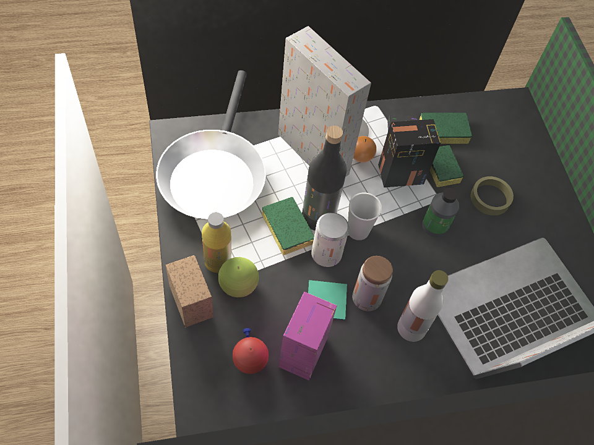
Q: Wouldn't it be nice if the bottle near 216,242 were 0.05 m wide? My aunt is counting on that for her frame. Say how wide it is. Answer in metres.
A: 0.06 m
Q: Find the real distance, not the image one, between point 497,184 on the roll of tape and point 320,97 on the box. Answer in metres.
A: 0.49 m
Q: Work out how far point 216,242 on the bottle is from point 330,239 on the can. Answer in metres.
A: 0.22 m
